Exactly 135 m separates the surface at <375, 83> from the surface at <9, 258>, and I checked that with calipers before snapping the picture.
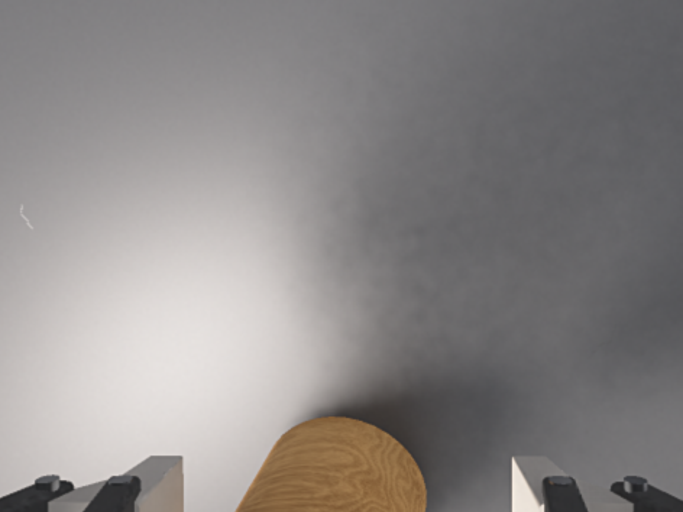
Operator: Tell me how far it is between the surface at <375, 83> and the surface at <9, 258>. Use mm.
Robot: It looks closer to 135mm, so I'd double-check that 135 m.
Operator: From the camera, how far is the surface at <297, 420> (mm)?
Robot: Somewhere near 206mm.
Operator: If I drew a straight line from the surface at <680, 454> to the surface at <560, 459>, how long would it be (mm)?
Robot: Around 34mm.
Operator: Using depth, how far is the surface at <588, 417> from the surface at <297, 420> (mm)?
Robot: Roughly 90mm in a straight line.
